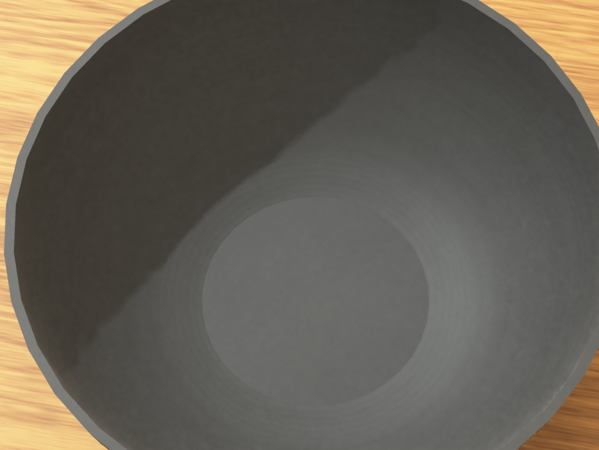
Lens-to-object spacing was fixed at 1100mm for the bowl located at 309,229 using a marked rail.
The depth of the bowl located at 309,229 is 1100mm.
